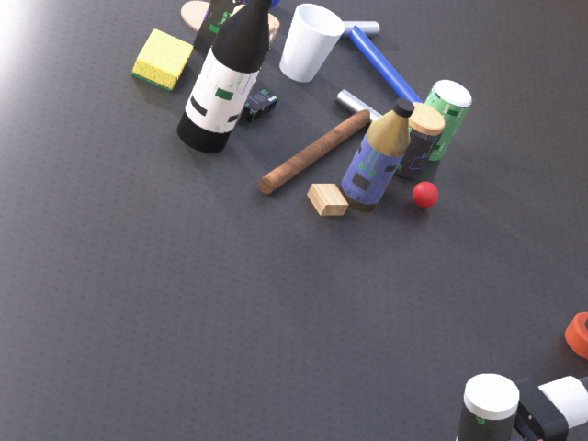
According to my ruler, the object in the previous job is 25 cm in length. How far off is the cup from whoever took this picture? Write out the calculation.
Actual span ~ 12.4 cm
Edges: (291, 77), (325, 9)
Span in pixels = sqrt((325 - 291)**2 + (77 - 9)**2) = 76 px
Focal length ~ 1600 px
Distance from the camera = focal length * actual span / span in pixels = 1600 * 12.4 / 76 = 261.1 cm
